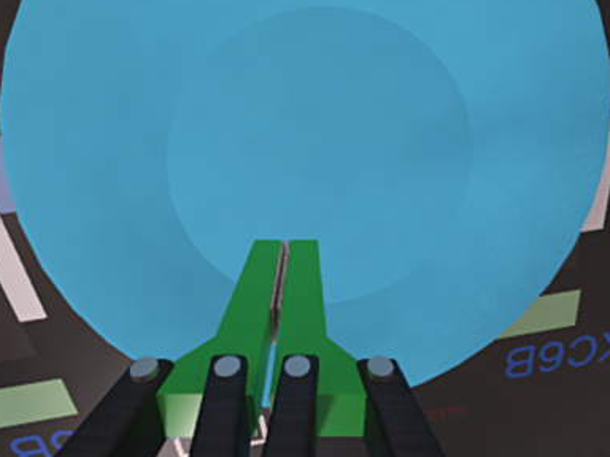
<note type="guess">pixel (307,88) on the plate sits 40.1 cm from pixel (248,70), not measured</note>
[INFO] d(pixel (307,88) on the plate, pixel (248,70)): 2.5 cm
